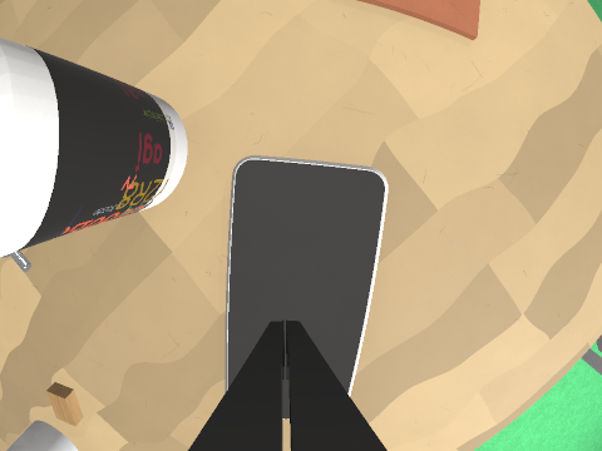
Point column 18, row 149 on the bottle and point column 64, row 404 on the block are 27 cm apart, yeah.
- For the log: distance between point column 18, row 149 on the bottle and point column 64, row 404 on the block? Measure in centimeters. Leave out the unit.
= 27
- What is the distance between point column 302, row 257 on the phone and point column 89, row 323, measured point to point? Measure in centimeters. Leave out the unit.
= 17.2
